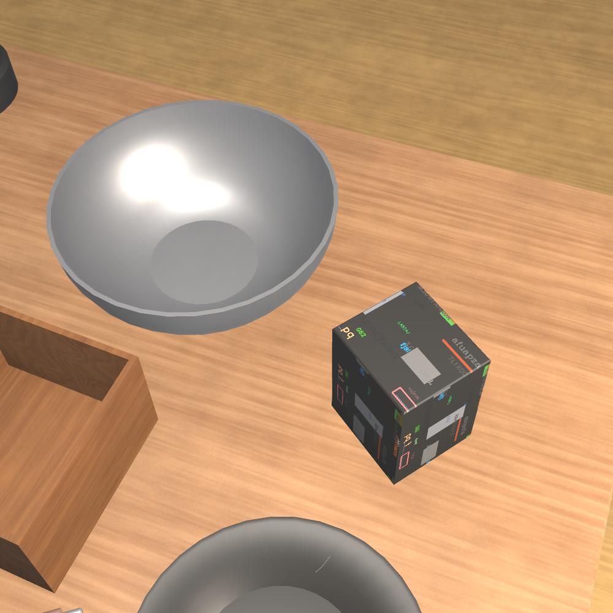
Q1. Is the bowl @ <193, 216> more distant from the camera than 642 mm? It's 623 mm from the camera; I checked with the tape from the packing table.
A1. no

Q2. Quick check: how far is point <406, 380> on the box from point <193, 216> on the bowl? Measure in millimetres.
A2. 239 mm

